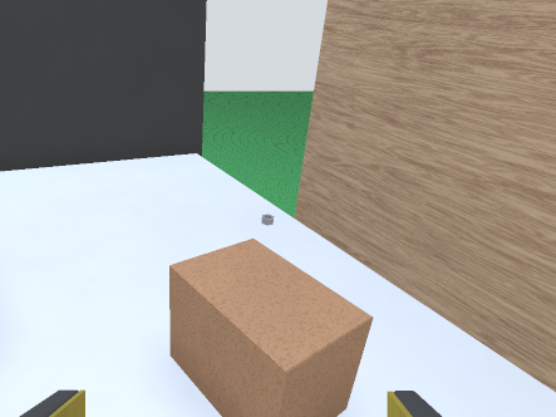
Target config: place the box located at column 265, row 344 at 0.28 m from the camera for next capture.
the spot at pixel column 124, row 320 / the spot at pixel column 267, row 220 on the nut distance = 0.25 m
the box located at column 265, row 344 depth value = 0.22 m
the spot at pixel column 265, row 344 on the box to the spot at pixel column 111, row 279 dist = 0.24 m
